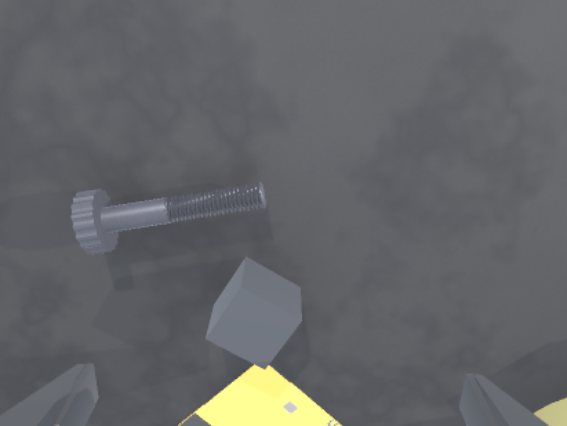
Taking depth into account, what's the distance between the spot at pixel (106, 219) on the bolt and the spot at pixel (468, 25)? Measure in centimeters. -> 11.7 centimetres
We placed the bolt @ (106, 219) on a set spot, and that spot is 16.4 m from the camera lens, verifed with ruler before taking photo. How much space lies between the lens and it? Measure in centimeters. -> It looks closer to 16.4 centimetres, so I'd double-check that 16.4 m.
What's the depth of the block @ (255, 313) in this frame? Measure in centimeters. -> 16.5 centimetres
